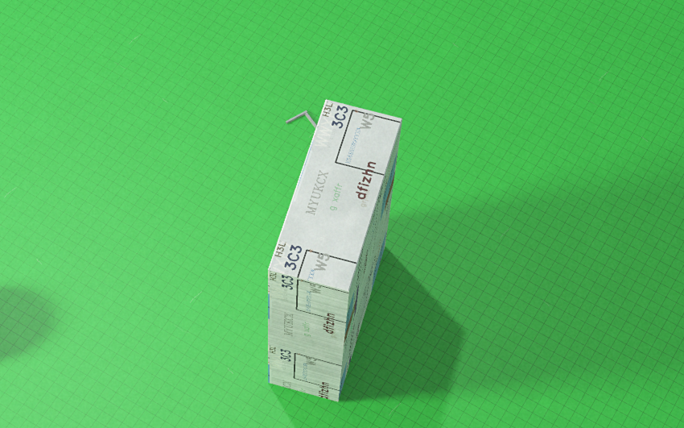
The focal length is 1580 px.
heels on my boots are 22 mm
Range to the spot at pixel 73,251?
1394 mm.
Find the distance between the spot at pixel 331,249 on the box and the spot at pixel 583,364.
304 mm.
